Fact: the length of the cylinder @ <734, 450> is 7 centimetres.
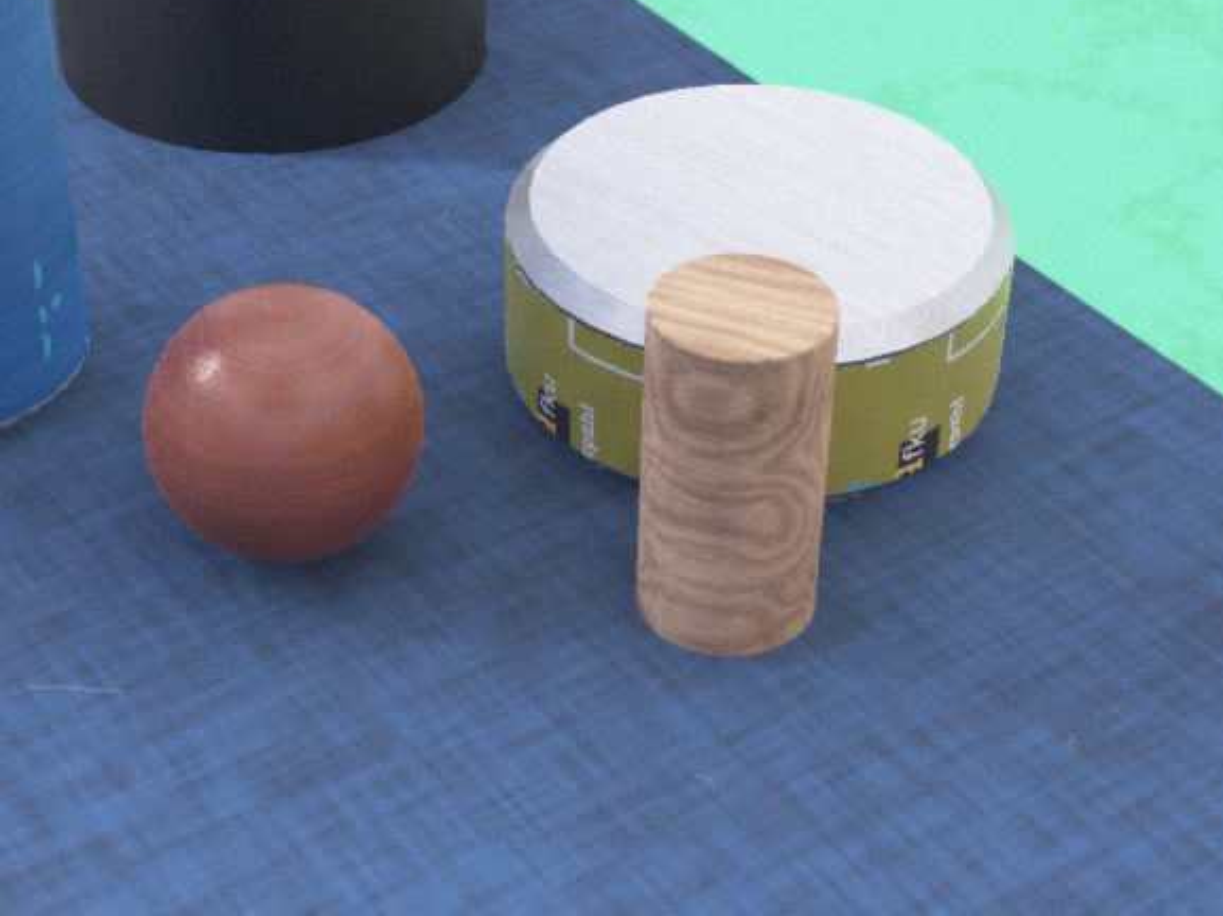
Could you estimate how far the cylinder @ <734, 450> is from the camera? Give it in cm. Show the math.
True span = 7.0 cm (given)
Opposite edges: (714, 653), (748, 254)
Span in pixels = √((748 − 714)² + (653 − 254)²) = 400 px
Focal length ≈ 2570 px
Distance = focal length × true span / span in pixels = 2570 × 7.0 / 400 = 45.0 cm
